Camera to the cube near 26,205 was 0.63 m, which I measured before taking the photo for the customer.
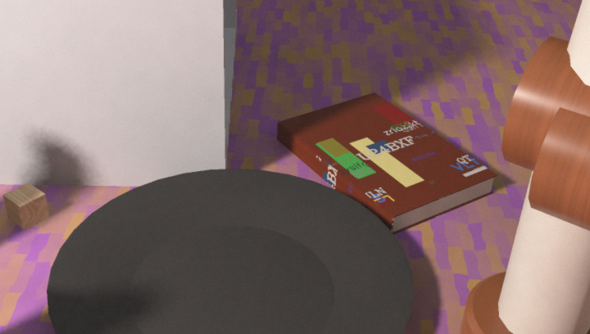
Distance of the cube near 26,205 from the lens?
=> 0.63 m, as you mentioned.
